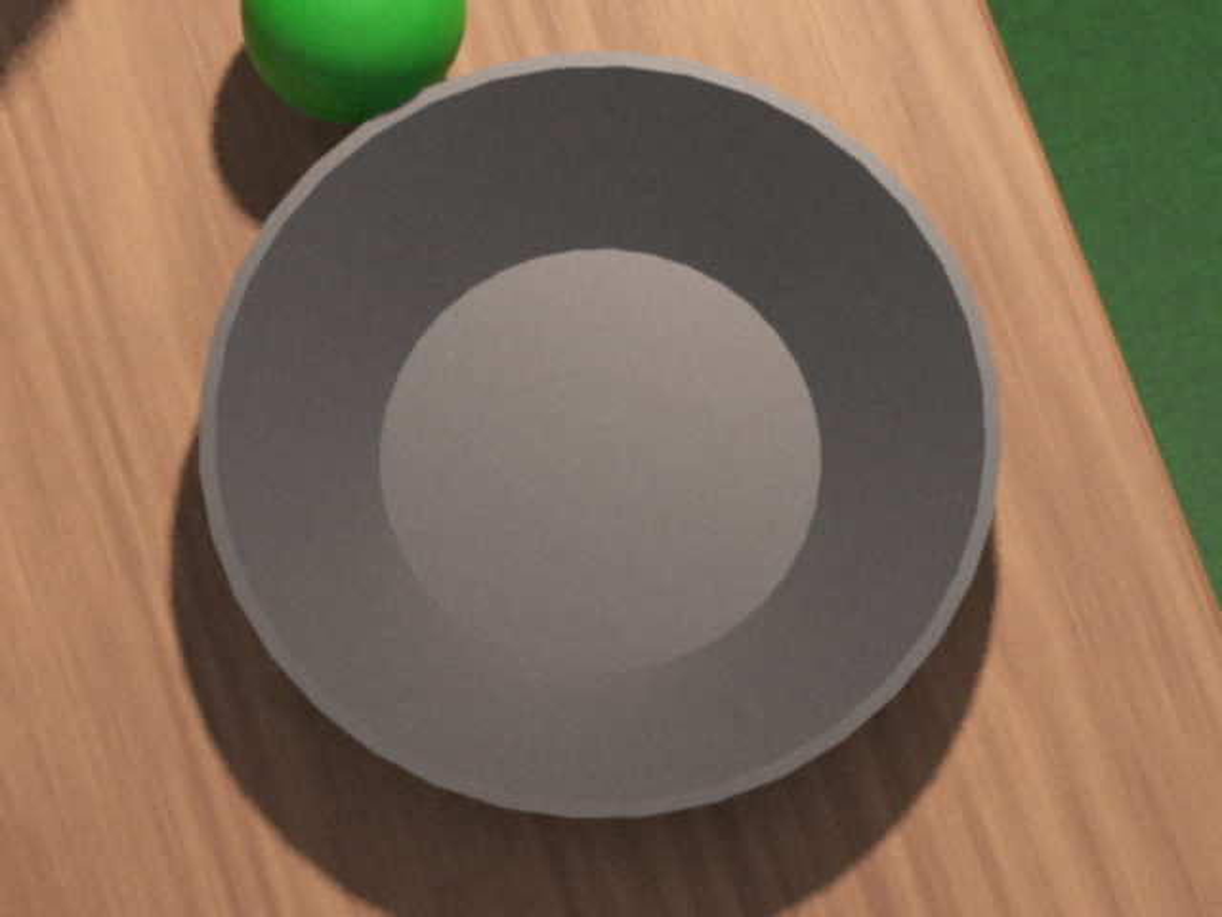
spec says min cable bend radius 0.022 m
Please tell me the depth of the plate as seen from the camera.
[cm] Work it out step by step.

Real size ≈ 14.7 cm
Opposite edges: (199, 434), (999, 434)
Apparent size = 999 - 199 = 800 px
Focal length ≈ 5380 px
Distance = focal length · real size / apparent size = 5380 · 14.7 / 800 = 98.9 cm
